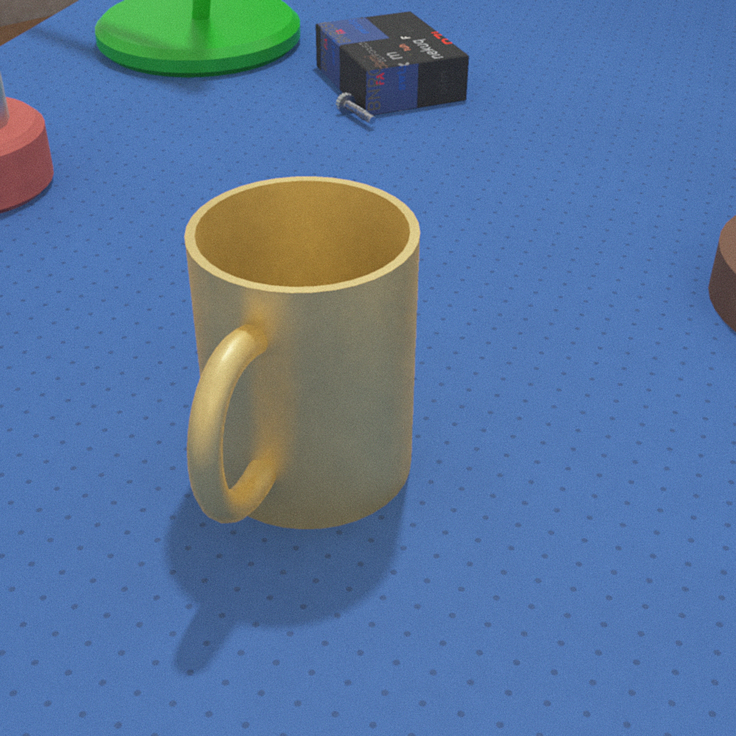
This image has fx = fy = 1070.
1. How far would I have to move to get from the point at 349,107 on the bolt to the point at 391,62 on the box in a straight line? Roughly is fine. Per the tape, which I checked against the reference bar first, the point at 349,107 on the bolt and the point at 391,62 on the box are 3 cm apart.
3 cm.
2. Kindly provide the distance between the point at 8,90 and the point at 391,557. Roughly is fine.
39 cm.
